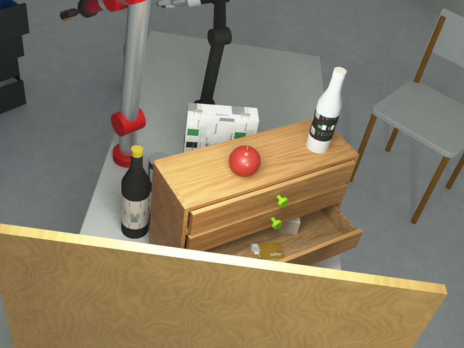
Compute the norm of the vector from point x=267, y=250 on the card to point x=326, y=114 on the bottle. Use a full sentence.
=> Measured point to point, point x=267, y=250 on the card and point x=326, y=114 on the bottle are 0.4 meters apart.
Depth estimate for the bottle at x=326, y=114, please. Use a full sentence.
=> Seen from the camera, the bottle at x=326, y=114 lies at a depth of 1.38 meters.
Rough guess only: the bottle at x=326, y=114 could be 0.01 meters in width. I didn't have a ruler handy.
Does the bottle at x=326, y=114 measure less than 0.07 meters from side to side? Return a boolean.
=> true
